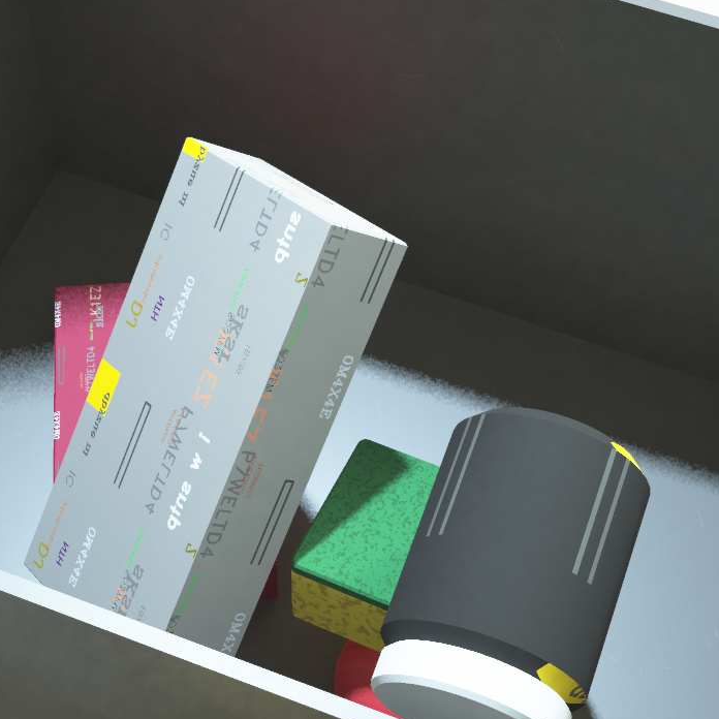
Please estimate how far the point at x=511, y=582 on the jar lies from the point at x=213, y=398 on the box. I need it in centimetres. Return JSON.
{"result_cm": 12.8}

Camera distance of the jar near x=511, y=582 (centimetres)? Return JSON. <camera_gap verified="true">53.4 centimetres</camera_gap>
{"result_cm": 53.4}

